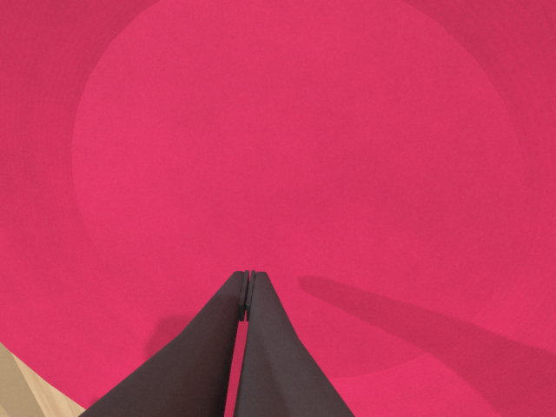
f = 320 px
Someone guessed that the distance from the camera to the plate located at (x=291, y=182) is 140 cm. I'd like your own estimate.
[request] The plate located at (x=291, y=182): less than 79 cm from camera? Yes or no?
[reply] Yes.
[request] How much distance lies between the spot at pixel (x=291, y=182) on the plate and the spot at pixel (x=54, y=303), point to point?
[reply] The direct distance between the spot at pixel (x=291, y=182) on the plate and the spot at pixel (x=54, y=303) works out to 12 cm.
